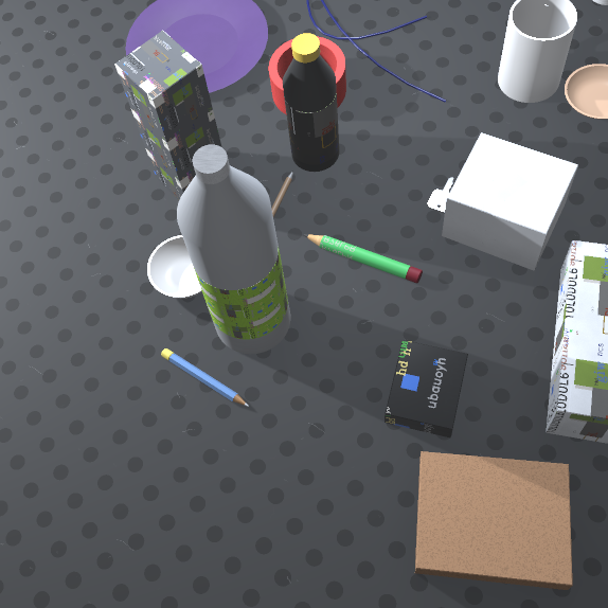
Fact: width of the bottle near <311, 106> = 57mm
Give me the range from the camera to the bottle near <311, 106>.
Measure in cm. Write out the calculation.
Physical span = 5.7 cm (as stated)
Opposite edges: (285, 103), (335, 100)
Span in pixels = sqrt((335 - 285)**2 + (103 - 100)**2) = 50 px
Focal length ~ 900 px
Distance = focal length * physical span / span in pixels = 900 * 5.7 / 50 = 102.6 cm
